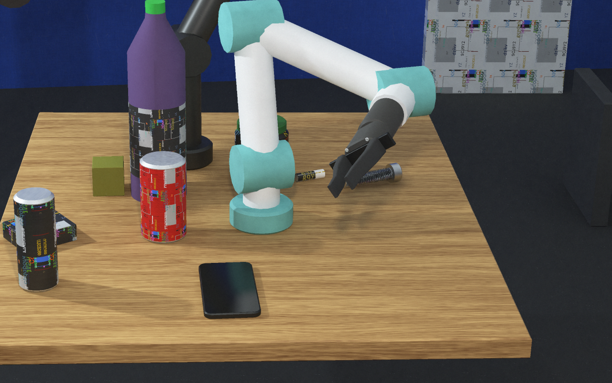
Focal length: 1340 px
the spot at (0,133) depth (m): 4.21
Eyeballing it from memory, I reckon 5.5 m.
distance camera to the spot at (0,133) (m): 4.21
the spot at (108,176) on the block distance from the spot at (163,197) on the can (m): 0.21
